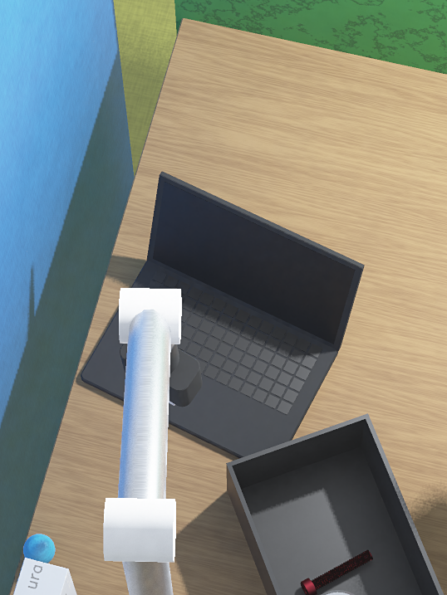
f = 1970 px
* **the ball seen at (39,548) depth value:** 2.63 metres
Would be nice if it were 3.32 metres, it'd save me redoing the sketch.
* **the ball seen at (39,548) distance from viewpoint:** 2.63 metres
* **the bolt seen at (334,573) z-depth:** 2.63 metres
